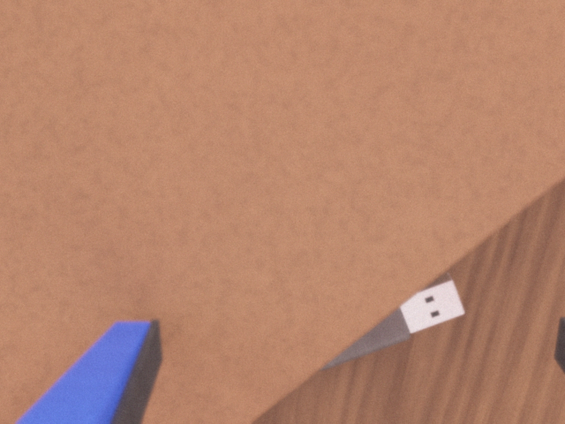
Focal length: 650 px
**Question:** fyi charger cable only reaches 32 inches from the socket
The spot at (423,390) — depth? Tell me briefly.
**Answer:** It's roughly 5.8 inches from the lens.

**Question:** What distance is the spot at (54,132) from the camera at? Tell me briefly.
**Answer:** The spot at (54,132) sits about 3.6 inches away.

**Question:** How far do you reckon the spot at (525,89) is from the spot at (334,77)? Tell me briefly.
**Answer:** Around 1.1 inches.

